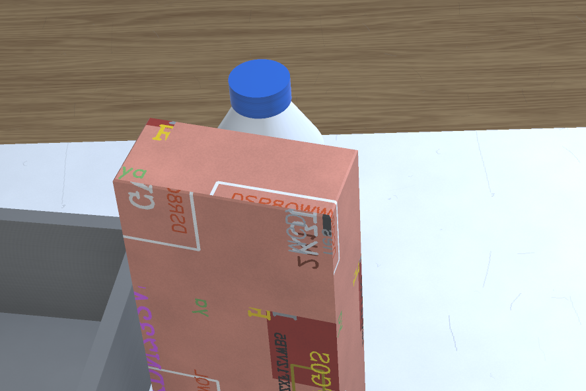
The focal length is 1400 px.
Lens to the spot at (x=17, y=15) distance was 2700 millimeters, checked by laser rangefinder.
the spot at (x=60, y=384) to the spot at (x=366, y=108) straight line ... 1576 millimeters.
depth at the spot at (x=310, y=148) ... 723 millimeters.
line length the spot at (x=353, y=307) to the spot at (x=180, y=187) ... 131 millimeters.
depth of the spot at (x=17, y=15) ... 2700 millimeters.
